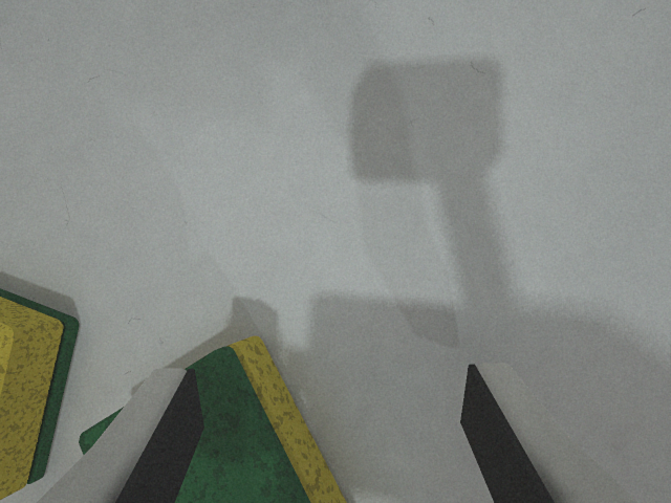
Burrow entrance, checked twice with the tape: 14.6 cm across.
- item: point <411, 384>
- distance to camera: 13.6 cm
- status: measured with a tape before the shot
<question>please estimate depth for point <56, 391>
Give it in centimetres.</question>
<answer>17.4 cm</answer>
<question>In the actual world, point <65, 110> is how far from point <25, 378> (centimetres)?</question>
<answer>12.7 cm</answer>
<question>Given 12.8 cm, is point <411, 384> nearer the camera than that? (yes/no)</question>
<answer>No</answer>
